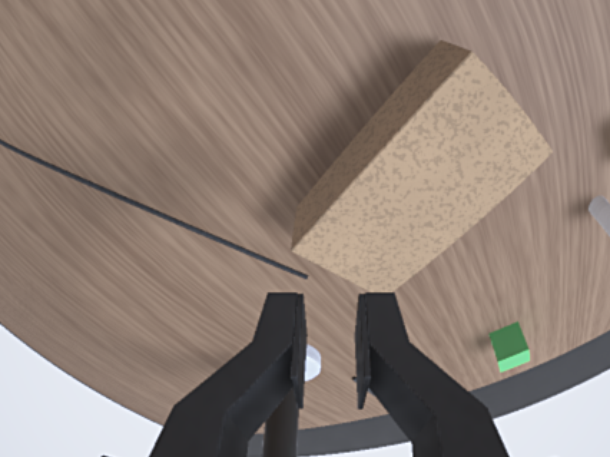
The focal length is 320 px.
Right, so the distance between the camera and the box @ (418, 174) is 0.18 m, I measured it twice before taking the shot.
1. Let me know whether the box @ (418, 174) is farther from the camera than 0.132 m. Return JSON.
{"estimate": true}
